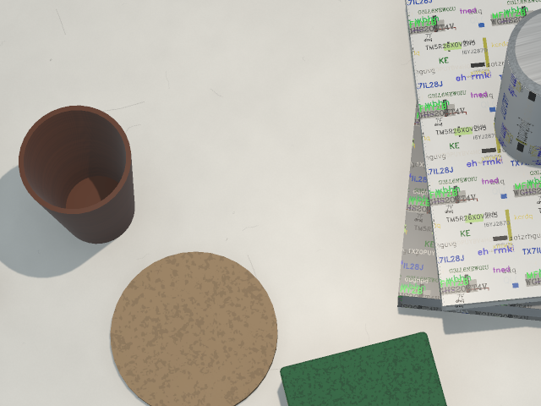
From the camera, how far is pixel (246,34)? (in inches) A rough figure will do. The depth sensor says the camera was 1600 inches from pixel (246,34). I think there's been a mix-up: it looks like 51 inches, not 1600 inches.
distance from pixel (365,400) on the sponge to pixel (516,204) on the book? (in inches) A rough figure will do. The distance is about 6 inches.
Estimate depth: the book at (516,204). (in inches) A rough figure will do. It's roughly 48 inches from the lens.
